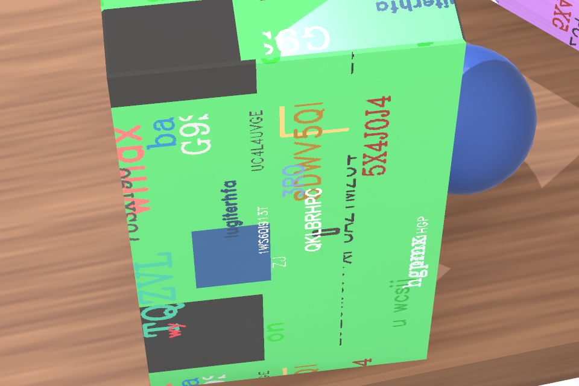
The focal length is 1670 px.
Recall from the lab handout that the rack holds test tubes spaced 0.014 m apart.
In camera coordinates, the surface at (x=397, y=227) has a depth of 0.49 m.
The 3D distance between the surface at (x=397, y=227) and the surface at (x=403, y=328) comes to 0.06 m.
